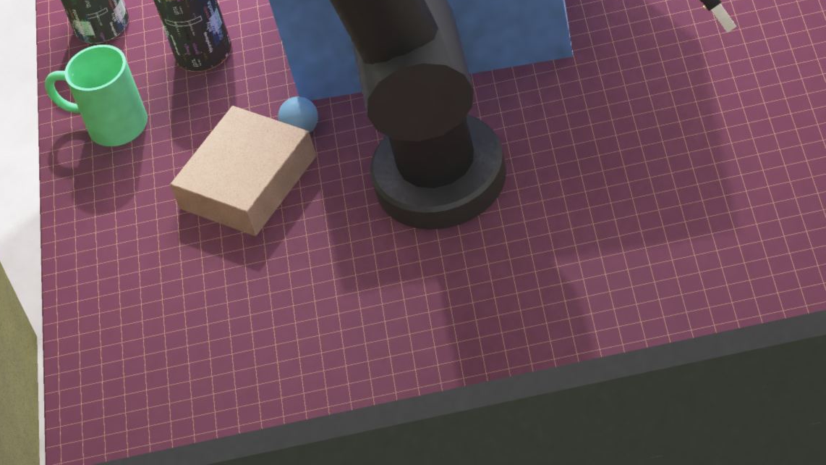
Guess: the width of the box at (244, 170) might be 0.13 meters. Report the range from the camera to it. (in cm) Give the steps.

Real size: about 10.8 cm
Edge pixels: (205, 140), (283, 199)
Size in pixels = sqrt((283 - 205)^2 + (199 - 140)^2) = 98 px
Focal length: about 2270 px
Depth = focal length * real size / size in pixels = 2270 * 10.8 / 98 = 250.2 cm
